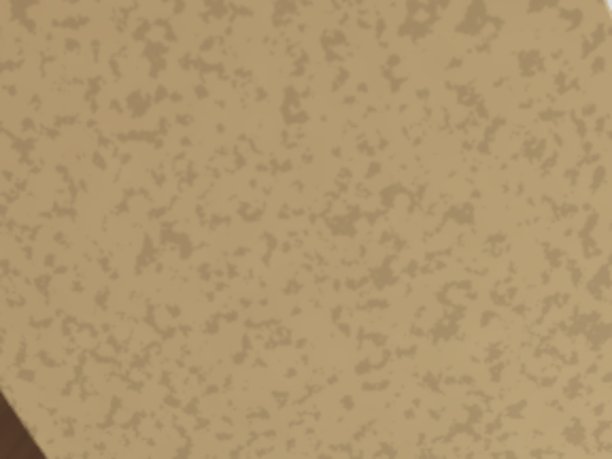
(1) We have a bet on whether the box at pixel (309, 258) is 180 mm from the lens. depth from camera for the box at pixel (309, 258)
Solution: 139 mm
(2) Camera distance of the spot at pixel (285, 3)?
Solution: 133 mm
